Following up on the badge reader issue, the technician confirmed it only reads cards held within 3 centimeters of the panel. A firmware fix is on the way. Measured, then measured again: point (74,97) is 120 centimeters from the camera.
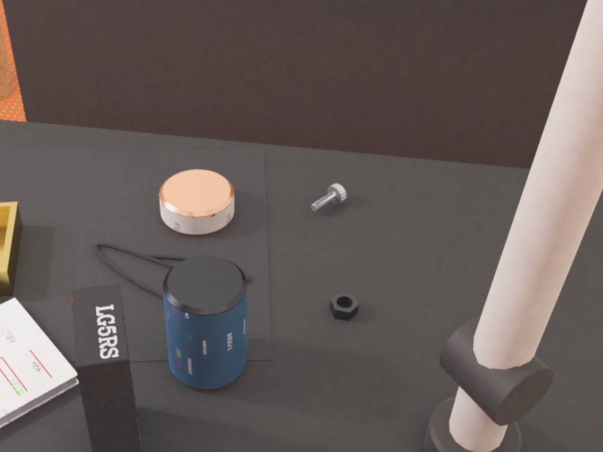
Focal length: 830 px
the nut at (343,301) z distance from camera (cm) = 76.2
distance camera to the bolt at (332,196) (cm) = 86.4
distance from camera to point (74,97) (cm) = 120
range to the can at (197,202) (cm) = 81.8
